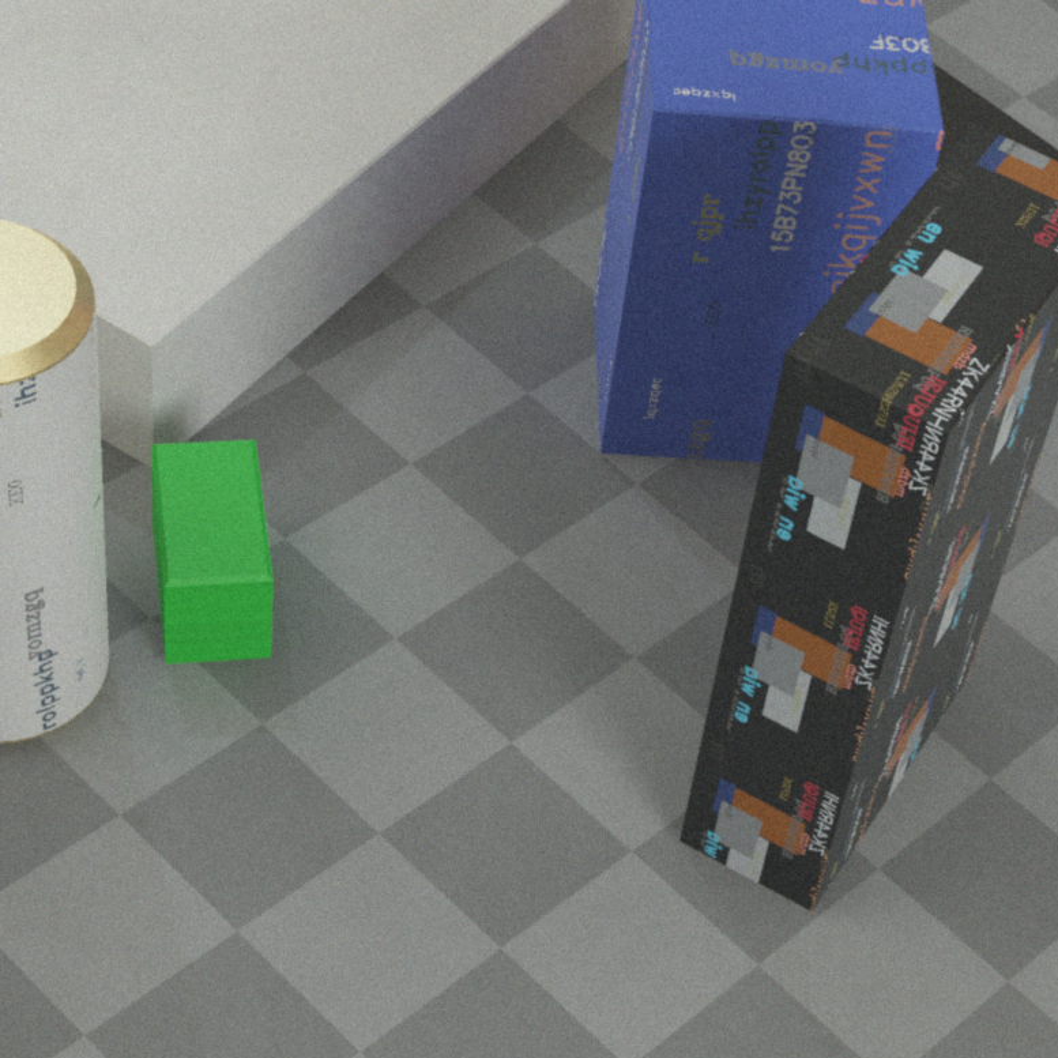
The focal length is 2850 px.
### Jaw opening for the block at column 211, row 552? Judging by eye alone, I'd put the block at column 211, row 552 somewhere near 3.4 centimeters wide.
About 2.8 centimeters.

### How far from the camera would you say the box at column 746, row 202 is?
About 73.8 centimeters.

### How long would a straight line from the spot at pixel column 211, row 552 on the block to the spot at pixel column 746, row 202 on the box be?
About 16.3 centimeters.

